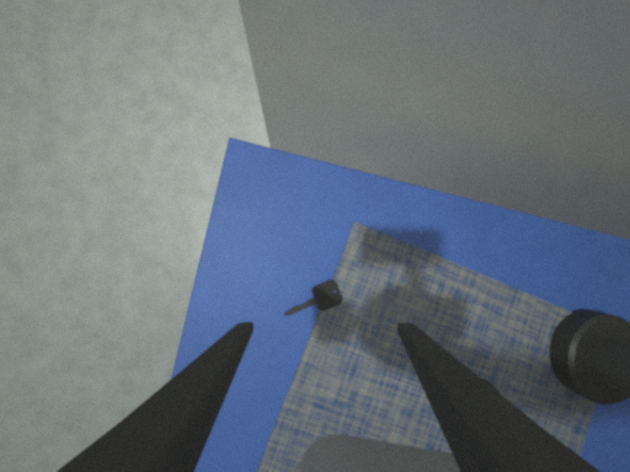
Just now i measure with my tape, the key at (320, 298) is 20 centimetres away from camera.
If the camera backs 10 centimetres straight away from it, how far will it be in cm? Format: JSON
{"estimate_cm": 30}
